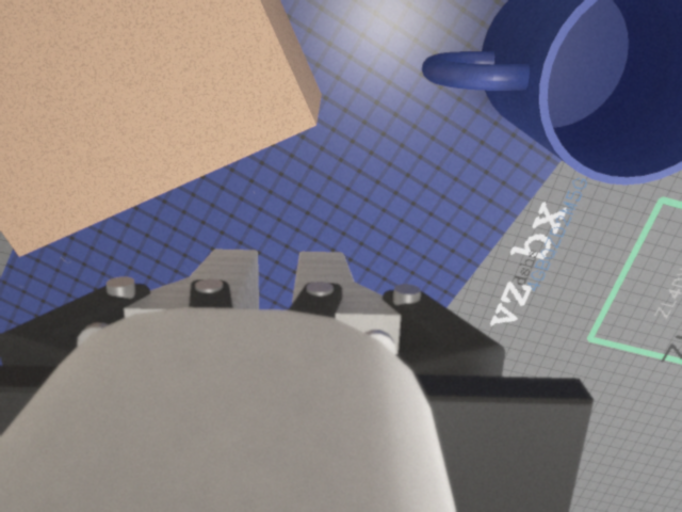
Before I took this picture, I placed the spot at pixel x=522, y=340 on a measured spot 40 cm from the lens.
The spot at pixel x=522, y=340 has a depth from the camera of 40 cm.
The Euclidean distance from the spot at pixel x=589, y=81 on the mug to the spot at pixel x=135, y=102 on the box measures 24.1 cm.
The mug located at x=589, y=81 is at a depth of 32.7 cm.
